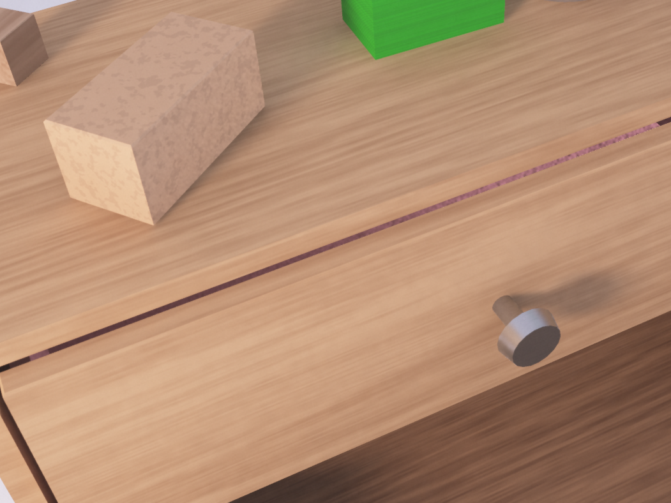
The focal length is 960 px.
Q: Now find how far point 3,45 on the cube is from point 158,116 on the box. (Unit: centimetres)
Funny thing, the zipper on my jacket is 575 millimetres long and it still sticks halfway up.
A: 12.2 centimeters
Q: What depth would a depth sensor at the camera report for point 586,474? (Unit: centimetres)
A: 58.3 centimeters
